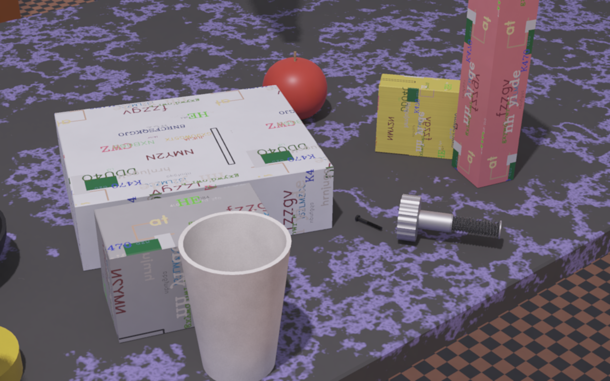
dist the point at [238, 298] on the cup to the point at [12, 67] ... 62 centimetres
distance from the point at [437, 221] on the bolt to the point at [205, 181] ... 19 centimetres
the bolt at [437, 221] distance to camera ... 79 centimetres
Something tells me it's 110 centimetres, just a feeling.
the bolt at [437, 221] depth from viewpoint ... 79 centimetres
